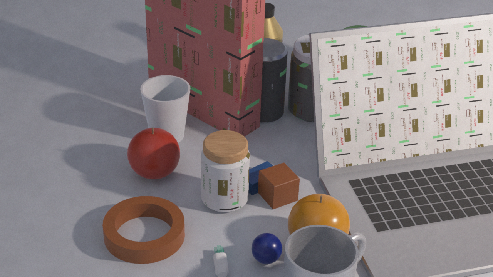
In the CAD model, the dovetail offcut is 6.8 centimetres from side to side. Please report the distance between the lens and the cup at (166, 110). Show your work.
Real size ≈ 6.4 cm
Endpoints: (143, 104), (186, 110)
Size in the image = √((186 - 143)² + (110 - 104)²) = 43 px
Focal length ≈ 870 px
Distance from the camera = focal length · real size / size in the image = 870 · 6.4 / 43 = 129.5 cm
